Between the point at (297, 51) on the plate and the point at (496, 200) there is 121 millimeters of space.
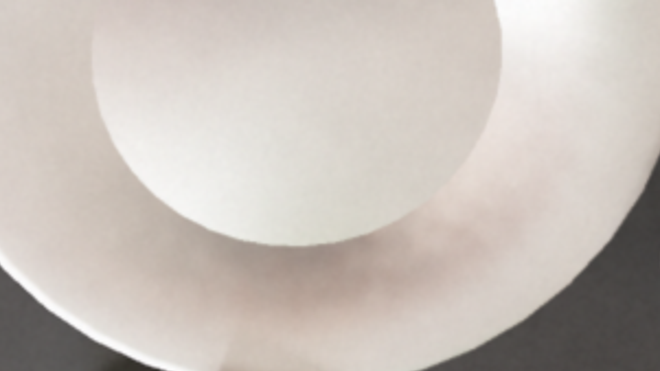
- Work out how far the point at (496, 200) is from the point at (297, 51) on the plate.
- The stated value is 121 millimeters.
